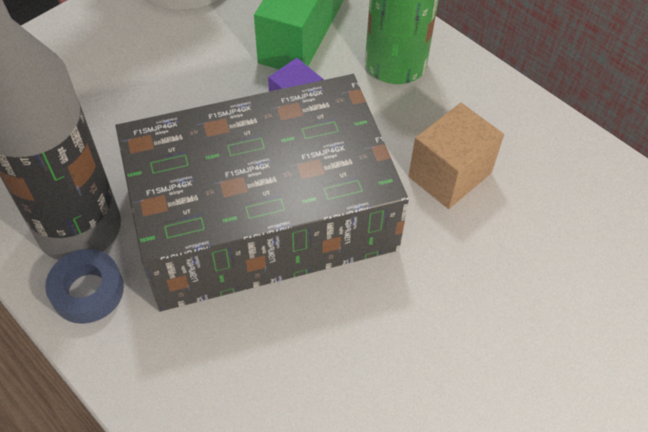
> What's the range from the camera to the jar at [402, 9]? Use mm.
708mm
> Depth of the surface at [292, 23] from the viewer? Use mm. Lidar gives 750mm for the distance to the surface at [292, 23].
750mm
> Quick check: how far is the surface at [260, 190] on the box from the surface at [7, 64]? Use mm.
211mm
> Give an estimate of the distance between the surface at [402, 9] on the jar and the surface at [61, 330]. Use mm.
410mm
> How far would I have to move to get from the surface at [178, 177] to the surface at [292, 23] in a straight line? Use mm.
214mm
